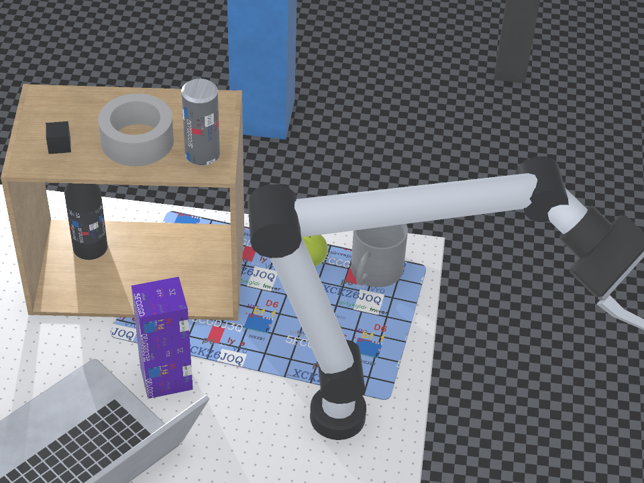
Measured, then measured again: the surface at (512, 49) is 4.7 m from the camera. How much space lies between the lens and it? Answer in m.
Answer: 4.7 m
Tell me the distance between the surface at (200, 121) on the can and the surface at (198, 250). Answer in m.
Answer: 0.52 m
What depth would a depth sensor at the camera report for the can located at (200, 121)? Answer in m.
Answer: 2.45 m
